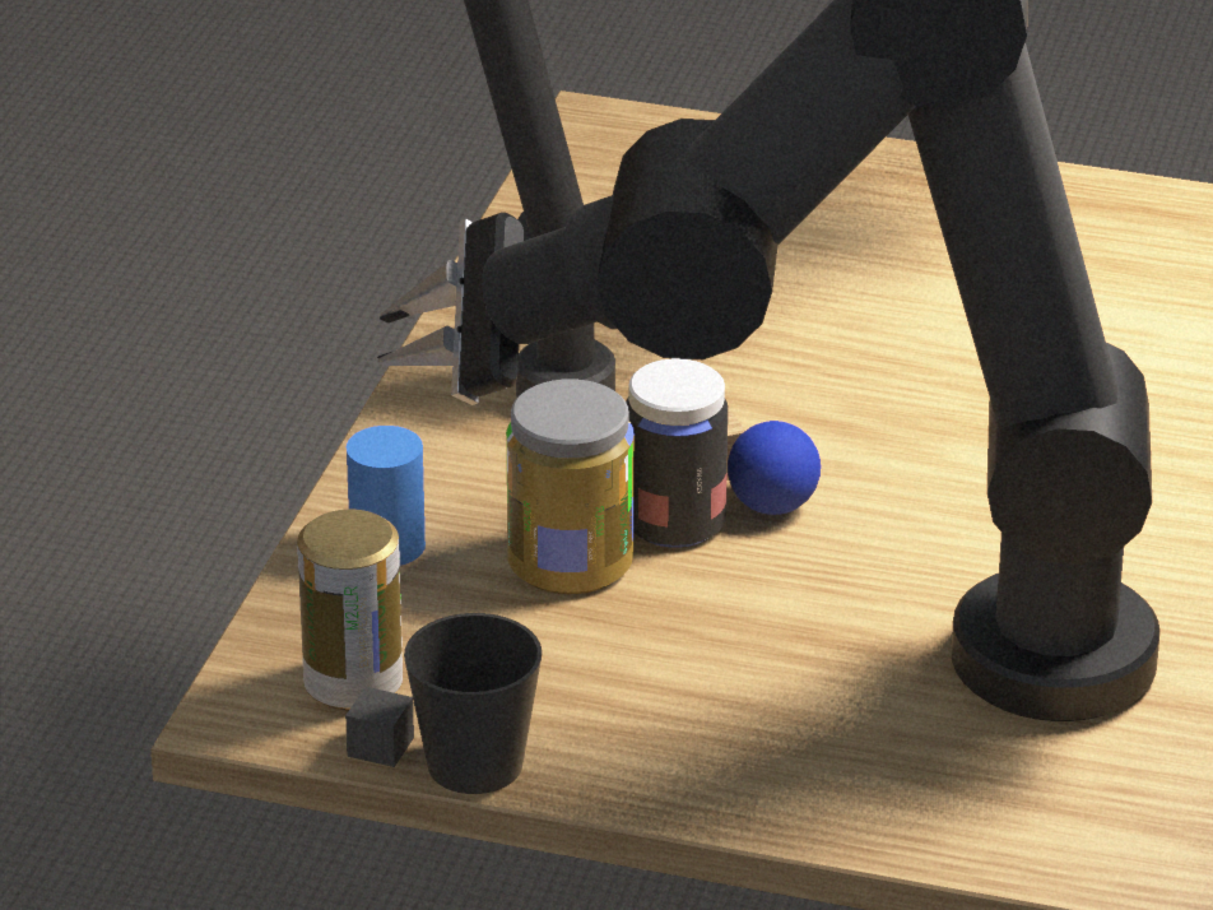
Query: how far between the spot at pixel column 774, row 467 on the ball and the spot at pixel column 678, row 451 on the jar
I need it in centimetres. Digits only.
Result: 8
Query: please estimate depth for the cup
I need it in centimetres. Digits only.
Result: 264
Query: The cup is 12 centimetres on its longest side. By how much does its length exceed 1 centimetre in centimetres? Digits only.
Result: 11
